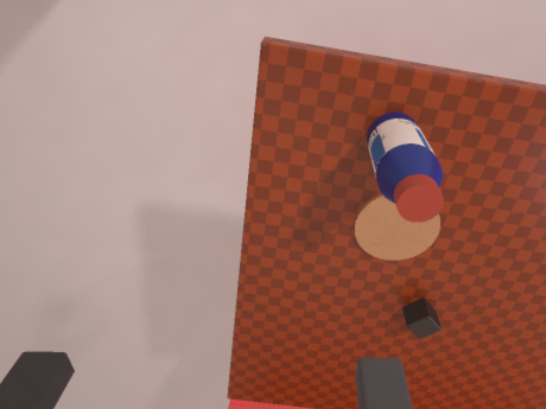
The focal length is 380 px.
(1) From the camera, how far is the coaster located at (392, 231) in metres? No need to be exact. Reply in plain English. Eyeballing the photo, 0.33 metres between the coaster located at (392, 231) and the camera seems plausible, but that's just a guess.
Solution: The depth is 0.38 metres.
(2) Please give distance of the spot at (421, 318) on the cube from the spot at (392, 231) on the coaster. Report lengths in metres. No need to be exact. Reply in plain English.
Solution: They're about 0.11 metres apart.
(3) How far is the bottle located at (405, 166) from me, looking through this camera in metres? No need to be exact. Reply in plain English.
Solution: I'd estimate 0.25 metres.
